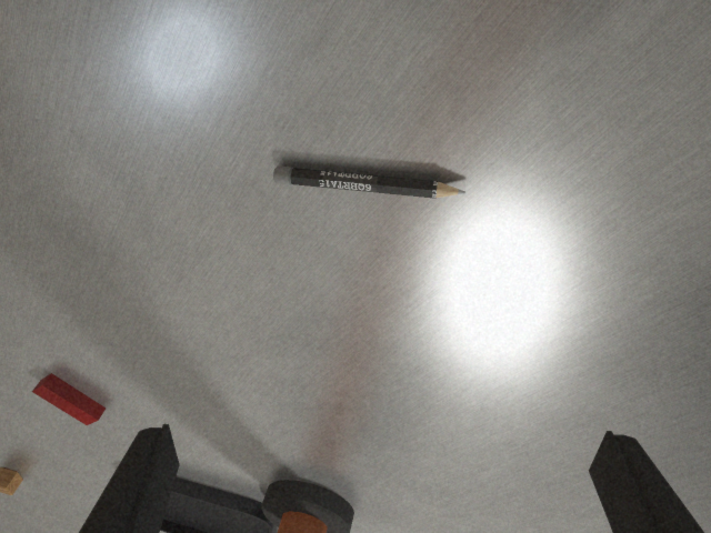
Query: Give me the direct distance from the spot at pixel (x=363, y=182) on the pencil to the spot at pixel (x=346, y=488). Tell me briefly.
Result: Looks like 34.7 cm.
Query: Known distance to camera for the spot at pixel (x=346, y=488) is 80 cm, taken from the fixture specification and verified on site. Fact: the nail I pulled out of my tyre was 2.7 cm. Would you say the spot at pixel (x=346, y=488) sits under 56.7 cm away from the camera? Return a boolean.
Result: False
